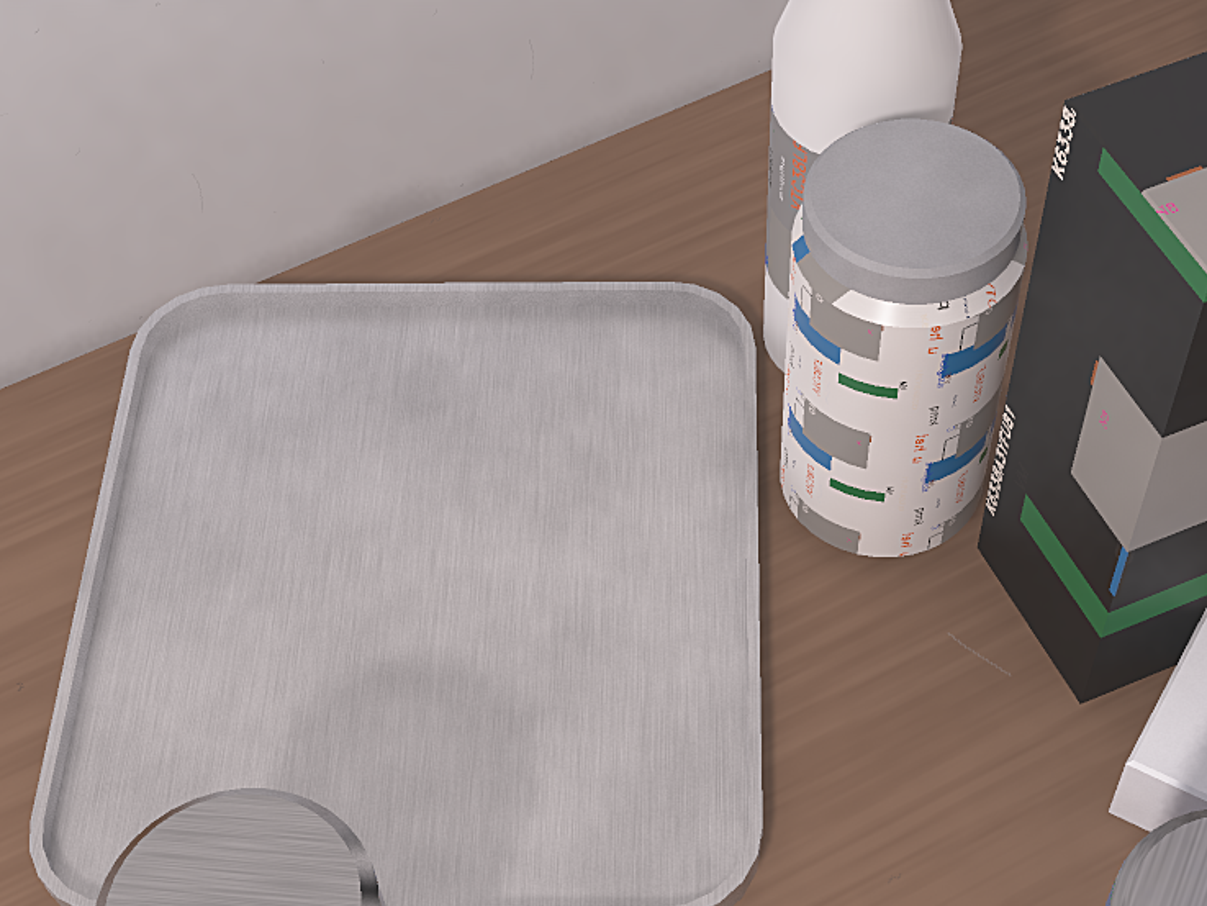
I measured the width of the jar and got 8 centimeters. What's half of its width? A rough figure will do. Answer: 4 centimeters
